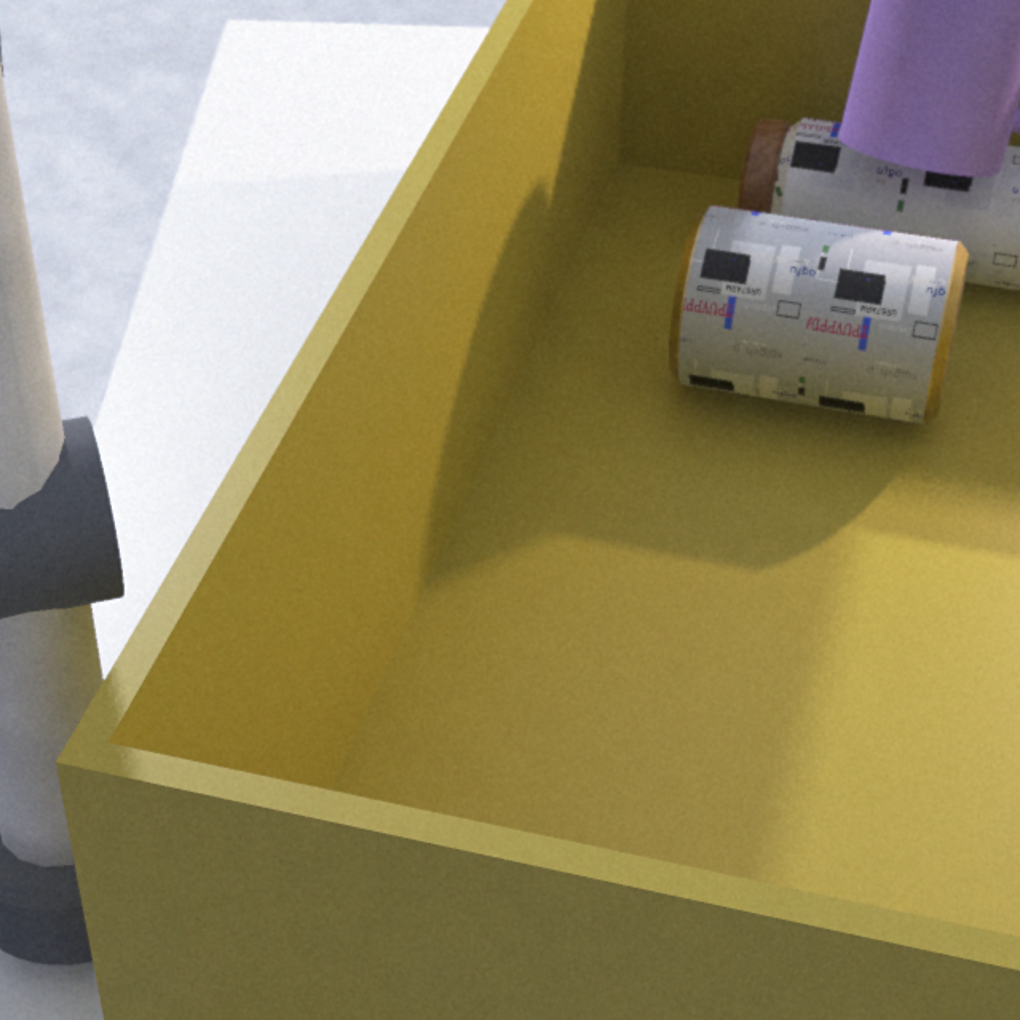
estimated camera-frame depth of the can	862 mm
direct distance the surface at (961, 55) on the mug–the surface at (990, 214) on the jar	87 mm
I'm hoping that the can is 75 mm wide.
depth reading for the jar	936 mm
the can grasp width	72 mm
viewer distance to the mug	871 mm
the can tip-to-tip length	110 mm
